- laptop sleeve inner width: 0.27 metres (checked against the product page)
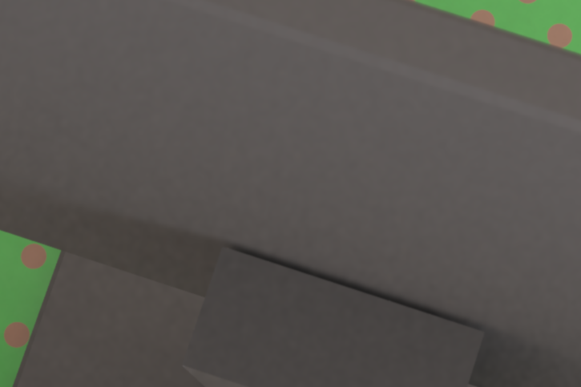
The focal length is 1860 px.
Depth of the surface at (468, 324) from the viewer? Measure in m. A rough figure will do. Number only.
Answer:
0.38
